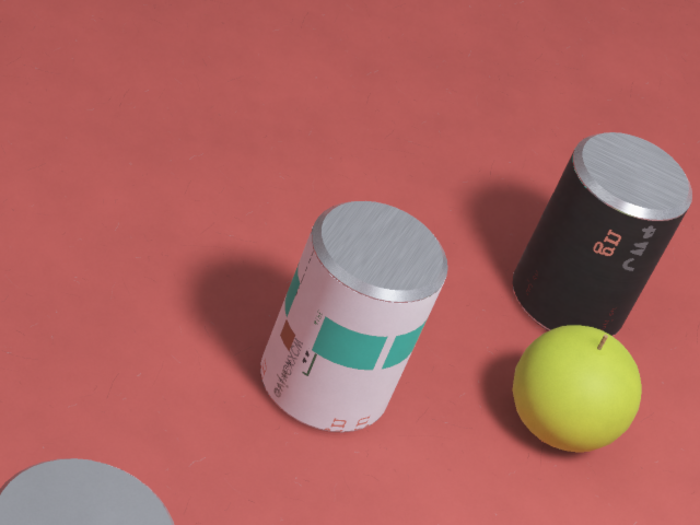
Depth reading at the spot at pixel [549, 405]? 40.4 inches
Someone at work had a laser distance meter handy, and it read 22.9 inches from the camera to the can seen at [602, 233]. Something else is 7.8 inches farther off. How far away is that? 30.7 inches
